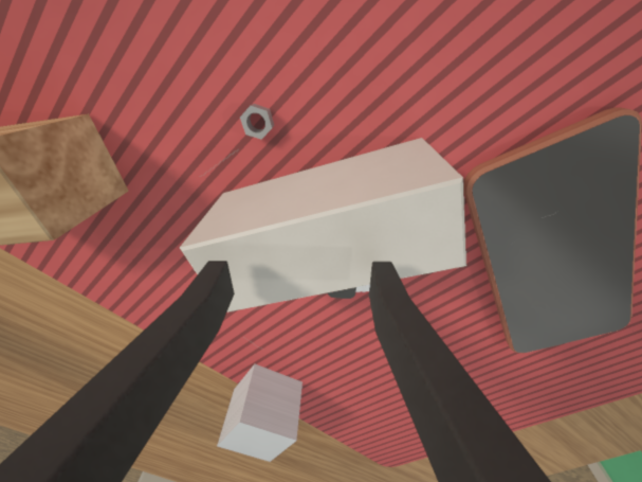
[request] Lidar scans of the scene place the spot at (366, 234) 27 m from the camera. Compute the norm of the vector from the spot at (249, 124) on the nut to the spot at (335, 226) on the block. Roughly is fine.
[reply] About 0.07 m.
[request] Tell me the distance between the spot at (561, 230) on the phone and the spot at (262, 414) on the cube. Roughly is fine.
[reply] I get 0.23 m.
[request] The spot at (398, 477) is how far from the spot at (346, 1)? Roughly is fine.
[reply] Around 0.46 m, point to point.
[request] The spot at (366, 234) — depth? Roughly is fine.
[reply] About 0.11 m, going by the photo. Is 27 m a typo?
